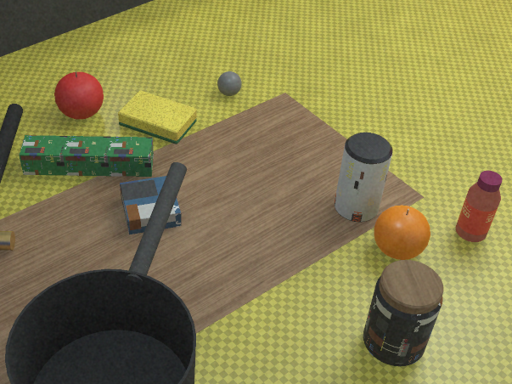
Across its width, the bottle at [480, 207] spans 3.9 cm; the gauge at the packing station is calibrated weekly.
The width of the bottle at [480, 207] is 3.9 cm.
